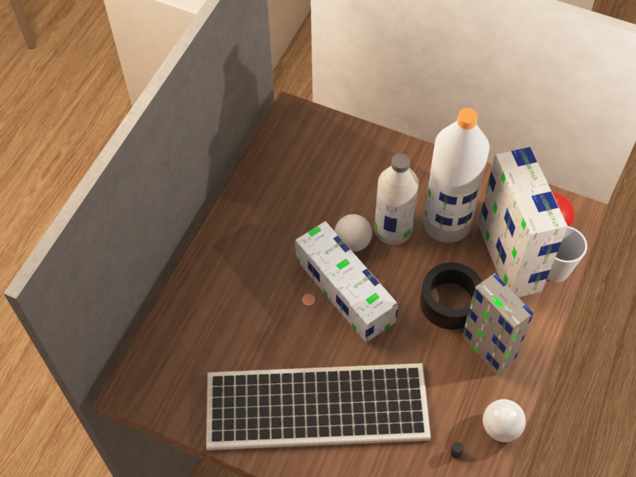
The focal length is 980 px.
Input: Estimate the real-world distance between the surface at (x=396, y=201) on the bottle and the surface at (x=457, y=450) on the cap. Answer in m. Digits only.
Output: 0.42
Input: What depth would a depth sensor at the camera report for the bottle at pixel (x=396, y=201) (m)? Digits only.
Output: 1.65
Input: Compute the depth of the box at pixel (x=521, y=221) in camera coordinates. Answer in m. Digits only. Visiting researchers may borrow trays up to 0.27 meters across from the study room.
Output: 1.55
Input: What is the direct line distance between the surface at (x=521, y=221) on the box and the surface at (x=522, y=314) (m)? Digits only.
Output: 0.15
